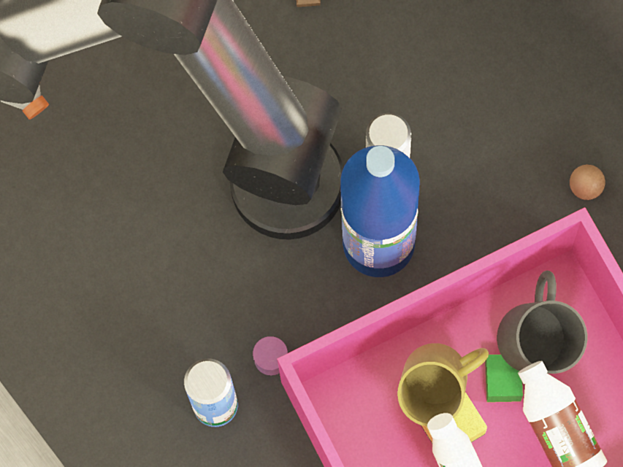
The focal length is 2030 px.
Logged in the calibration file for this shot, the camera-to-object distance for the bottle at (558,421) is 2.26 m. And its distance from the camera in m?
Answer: 2.26 m
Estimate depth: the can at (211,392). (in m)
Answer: 2.3 m
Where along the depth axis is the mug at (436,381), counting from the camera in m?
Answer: 2.38 m
